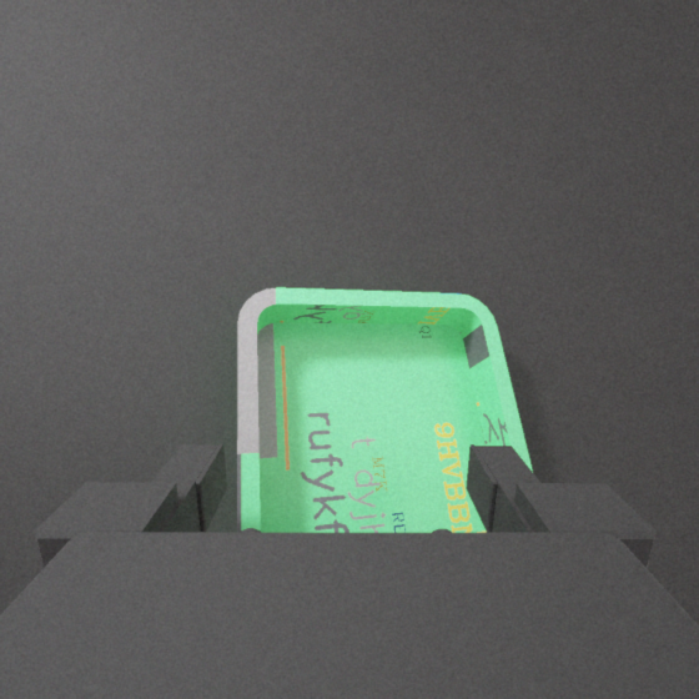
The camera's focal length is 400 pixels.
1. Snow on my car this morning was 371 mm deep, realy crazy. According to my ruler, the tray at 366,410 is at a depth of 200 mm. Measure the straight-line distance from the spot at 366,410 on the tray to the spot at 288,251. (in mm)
About 99 mm
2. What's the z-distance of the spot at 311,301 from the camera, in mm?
About 191 mm
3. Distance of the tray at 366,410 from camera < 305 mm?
Yes
